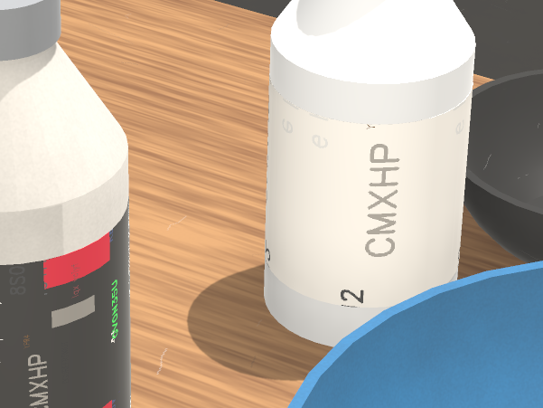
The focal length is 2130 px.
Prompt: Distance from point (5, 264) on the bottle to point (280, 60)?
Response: 0.127 m

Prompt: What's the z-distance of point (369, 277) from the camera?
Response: 0.617 m

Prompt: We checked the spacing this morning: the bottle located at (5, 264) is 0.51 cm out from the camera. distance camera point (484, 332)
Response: 0.544 m

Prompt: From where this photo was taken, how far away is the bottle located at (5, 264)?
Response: 0.51 cm can't be right. It looks like about 0.505 m.

